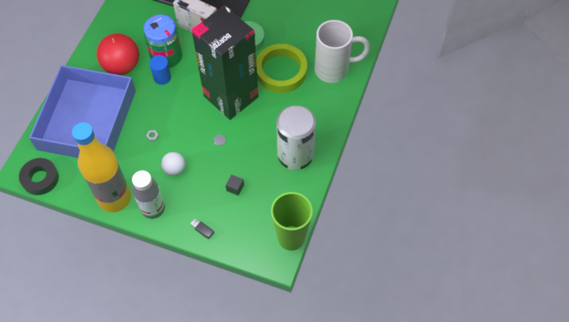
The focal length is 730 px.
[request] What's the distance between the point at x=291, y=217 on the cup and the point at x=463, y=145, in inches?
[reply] 47.2
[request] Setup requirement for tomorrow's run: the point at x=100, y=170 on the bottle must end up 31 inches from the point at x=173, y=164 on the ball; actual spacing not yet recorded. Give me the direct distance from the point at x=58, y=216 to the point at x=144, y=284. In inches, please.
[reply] 13.8
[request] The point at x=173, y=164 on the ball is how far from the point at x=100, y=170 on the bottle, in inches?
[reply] 6.3
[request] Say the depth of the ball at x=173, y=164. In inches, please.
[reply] 50.3
